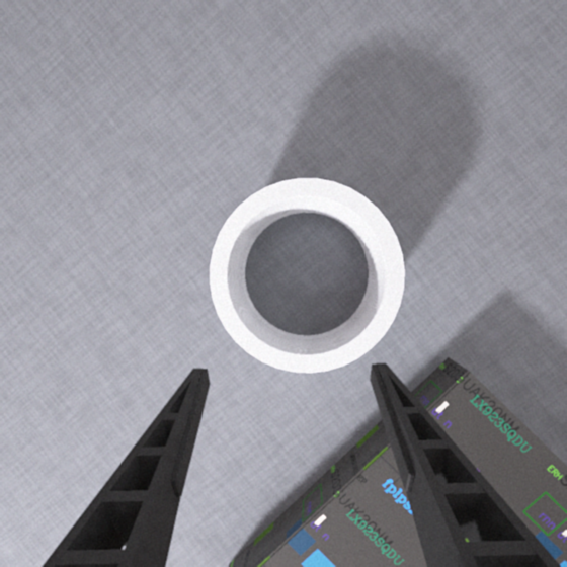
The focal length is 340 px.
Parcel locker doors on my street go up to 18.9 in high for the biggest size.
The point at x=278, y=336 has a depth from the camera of 7.7 in.
